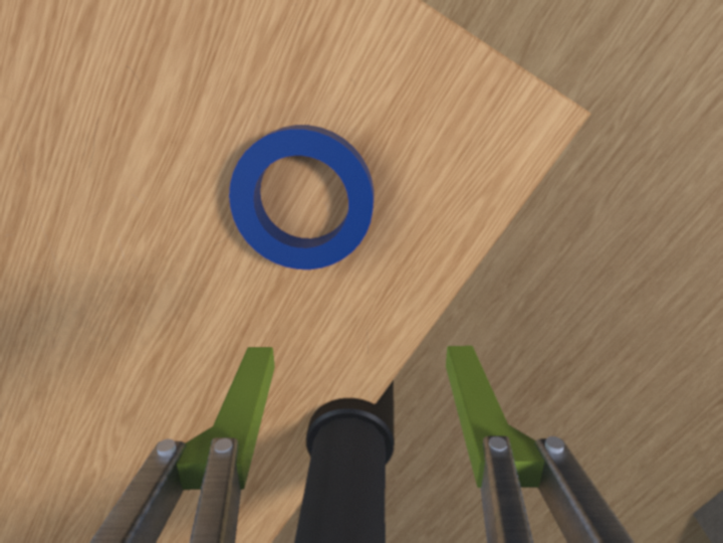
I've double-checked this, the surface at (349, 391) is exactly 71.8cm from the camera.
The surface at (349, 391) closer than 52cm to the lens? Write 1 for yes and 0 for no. 0
